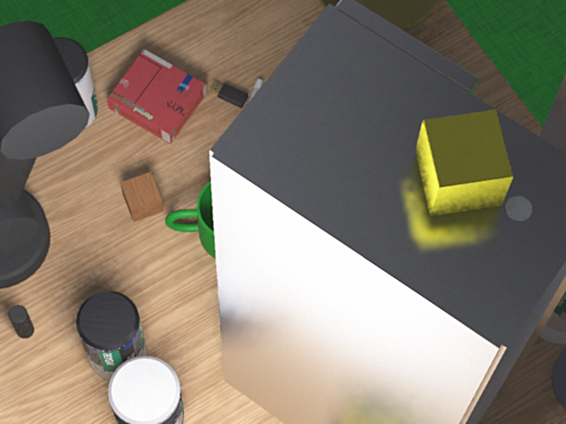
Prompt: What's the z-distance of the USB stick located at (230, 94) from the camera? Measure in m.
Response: around 1.759 meters

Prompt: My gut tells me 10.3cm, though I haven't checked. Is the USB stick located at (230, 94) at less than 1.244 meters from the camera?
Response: no

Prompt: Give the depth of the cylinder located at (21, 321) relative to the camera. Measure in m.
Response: around 1.595 meters

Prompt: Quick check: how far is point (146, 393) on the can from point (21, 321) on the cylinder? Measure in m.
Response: around 0.177 meters

